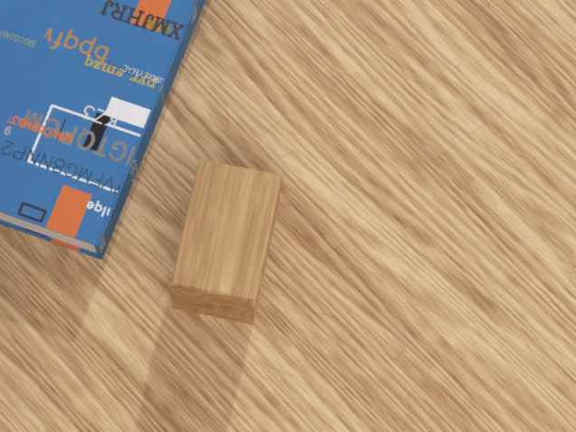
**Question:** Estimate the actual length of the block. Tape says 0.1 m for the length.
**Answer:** 0.1 m

